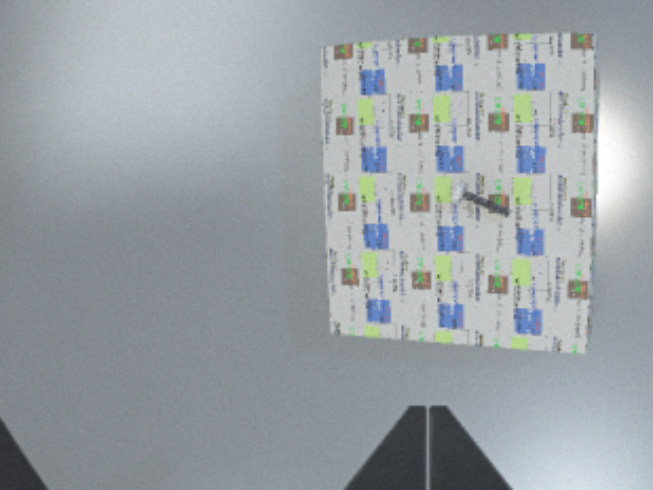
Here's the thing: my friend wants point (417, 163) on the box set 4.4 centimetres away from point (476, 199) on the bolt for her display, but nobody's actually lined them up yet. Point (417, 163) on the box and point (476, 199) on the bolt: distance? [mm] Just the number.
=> 47
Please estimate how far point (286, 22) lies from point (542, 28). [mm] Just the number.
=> 200
